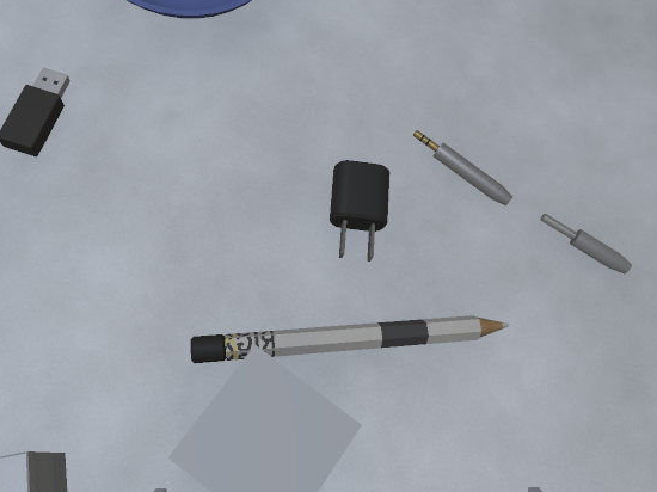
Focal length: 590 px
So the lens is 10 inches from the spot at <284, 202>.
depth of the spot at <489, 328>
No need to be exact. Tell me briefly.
The scene depth at the spot at <489, 328> is 9 inches.
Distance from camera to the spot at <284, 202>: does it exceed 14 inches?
No.
